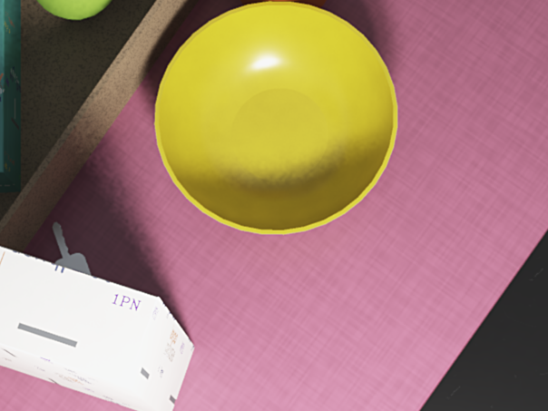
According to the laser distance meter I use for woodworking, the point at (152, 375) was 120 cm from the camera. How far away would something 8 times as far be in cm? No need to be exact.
960 cm.
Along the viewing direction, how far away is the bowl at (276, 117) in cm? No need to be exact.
140 cm.
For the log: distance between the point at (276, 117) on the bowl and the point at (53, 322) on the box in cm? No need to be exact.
36 cm.
